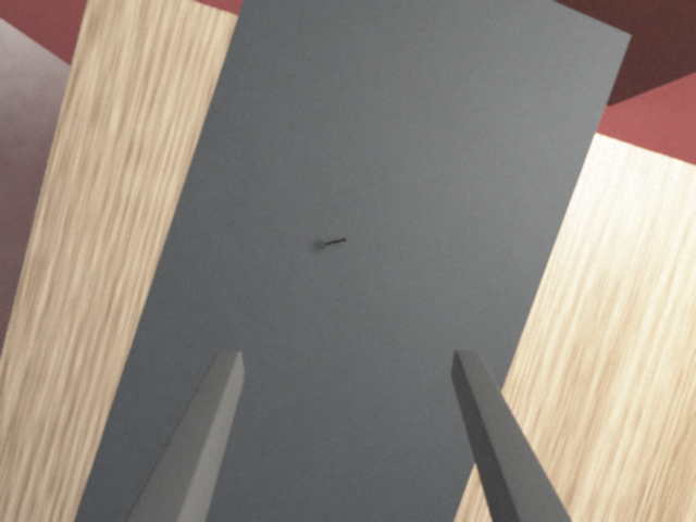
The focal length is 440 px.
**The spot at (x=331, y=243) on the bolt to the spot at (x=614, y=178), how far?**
10.7 inches.

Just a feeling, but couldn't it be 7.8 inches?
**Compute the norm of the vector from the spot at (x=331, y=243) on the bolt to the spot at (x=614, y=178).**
10.7 inches.

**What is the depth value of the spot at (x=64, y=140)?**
14.3 inches.

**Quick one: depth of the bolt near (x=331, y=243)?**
15.1 inches.

